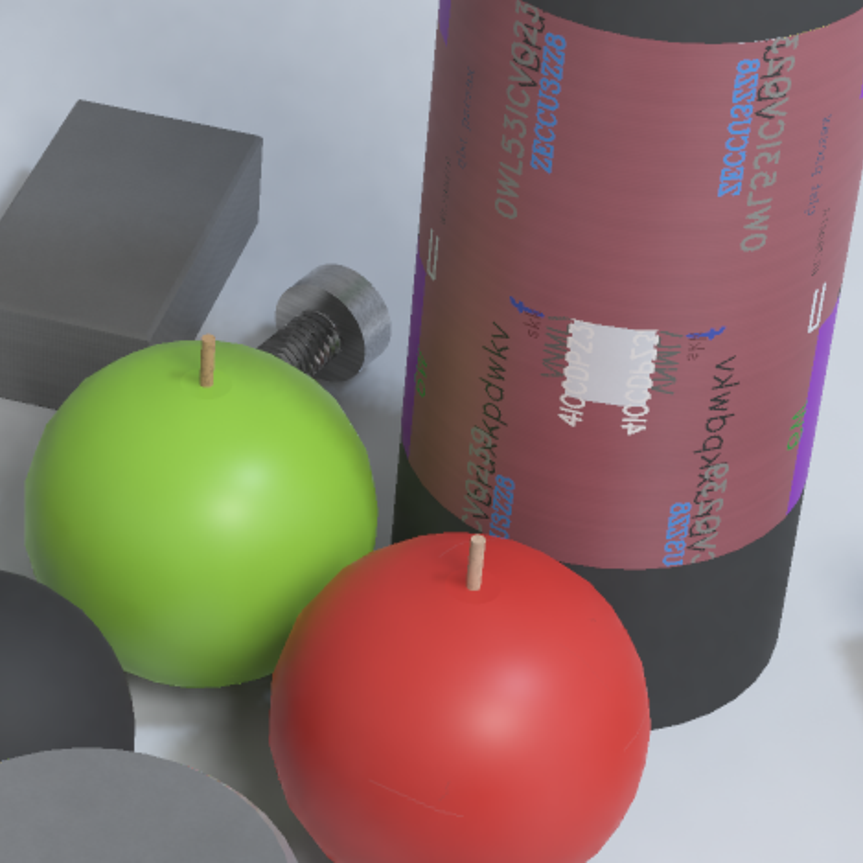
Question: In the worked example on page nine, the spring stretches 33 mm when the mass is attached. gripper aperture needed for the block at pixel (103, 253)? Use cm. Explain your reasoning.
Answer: Distance ~ 75.8 cm
Edge pixels: (7, 208), (206, 316)
Span in pixels = sqrt((206 - 7)**2 + (316 - 208)**2) = 226 px
Focal length ~ 3600 px
Actual span = distance * span in pixels / focal length = 75.8 * 226 / 3600 = 4.8 cm
